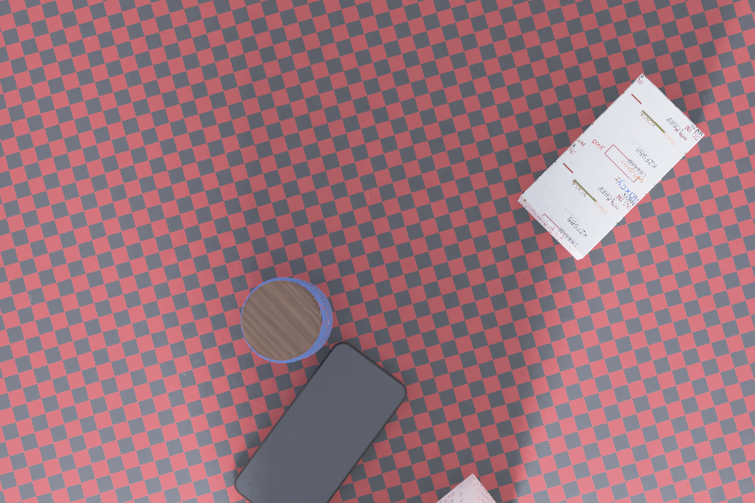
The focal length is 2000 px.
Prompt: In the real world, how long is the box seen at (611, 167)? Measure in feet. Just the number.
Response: 0.4

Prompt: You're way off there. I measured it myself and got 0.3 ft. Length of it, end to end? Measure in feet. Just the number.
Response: 0.3

